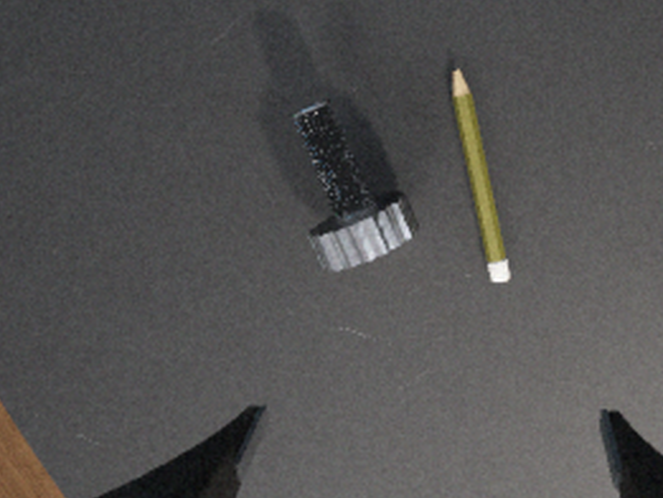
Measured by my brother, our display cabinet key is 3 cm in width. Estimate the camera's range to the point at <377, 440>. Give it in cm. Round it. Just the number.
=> 41
